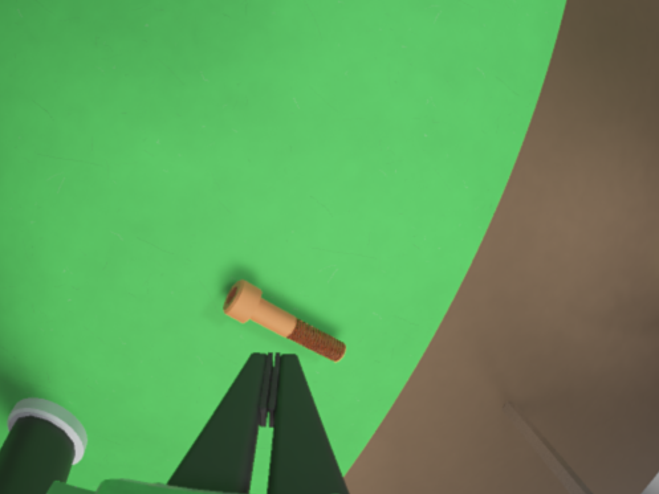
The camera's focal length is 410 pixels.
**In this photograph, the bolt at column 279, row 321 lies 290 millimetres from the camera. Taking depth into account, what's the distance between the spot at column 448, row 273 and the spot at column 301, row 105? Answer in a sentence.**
I get 182 millimetres.

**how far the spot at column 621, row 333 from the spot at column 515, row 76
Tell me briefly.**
Straight line: 1656 millimetres.

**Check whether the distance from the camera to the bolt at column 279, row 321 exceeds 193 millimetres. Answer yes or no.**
yes

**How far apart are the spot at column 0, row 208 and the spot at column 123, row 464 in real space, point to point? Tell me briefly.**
Straight line: 269 millimetres.

